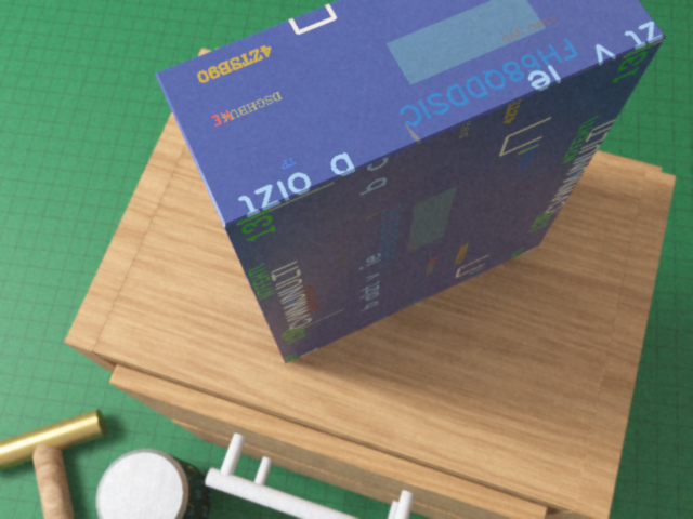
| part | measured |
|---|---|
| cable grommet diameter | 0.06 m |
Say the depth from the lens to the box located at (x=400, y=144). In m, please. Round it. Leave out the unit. 0.24
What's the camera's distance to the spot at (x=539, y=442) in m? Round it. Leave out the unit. 0.4
